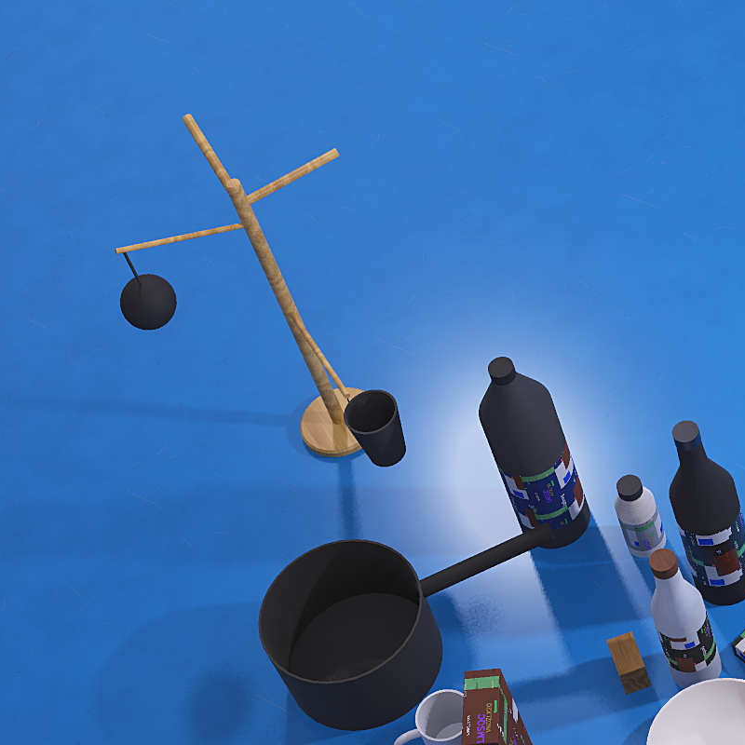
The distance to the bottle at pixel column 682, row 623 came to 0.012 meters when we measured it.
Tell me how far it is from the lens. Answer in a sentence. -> I think there's been a mix-up: it looks like 2.84 meters, not 0.012 meters.
